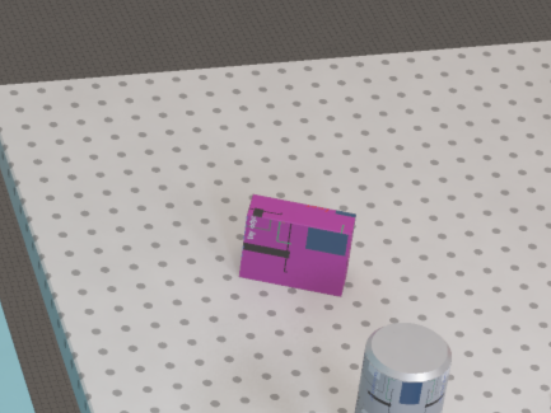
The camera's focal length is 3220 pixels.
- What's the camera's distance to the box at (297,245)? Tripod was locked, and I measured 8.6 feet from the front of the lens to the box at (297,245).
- 8.6 feet
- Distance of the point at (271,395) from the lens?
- 8.4 feet
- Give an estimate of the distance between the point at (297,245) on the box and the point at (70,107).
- 1 foot
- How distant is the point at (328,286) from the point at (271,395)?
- 0.4 feet
